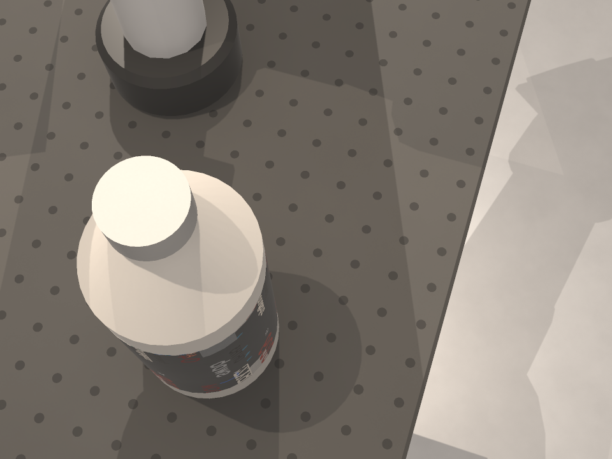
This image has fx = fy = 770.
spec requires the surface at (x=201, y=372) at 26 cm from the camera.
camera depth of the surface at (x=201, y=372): 31 cm.
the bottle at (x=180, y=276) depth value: 25 cm.
